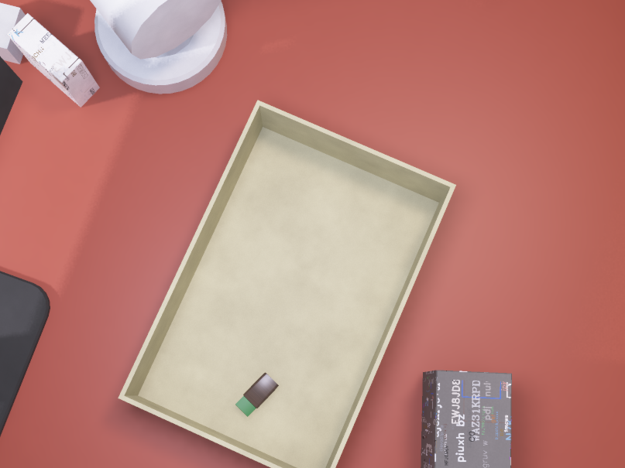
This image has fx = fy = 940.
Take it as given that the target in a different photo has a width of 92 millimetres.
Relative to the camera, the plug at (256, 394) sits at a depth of 899 millimetres.
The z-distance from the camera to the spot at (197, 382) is 907 millimetres.
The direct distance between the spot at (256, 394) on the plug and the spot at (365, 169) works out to 245 millimetres.
